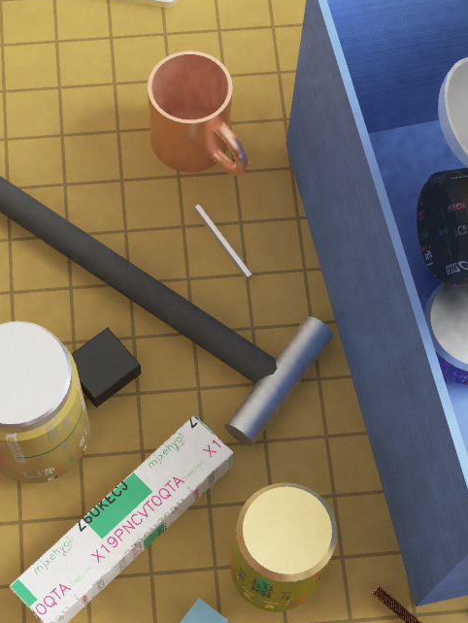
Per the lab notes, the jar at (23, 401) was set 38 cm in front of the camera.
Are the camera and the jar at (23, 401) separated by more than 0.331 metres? Yes
